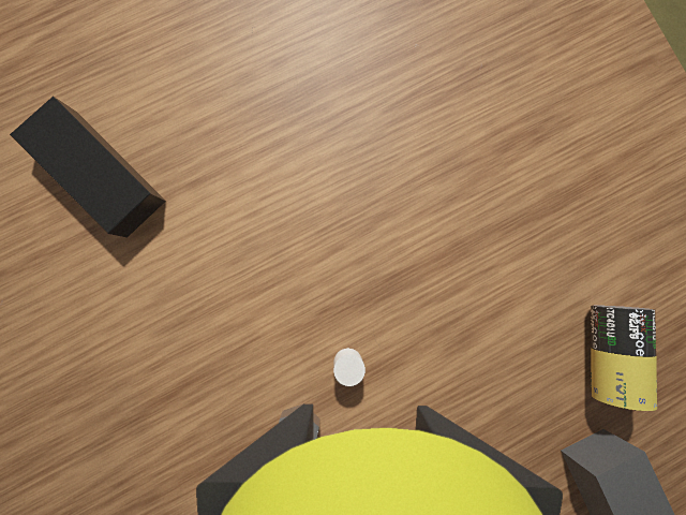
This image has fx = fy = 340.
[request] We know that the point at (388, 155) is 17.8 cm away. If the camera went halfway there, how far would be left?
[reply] It works out to 8.9 cm.
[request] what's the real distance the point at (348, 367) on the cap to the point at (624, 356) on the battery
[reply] I get 12.5 cm.
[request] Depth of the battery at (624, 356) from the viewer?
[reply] 15.4 cm.
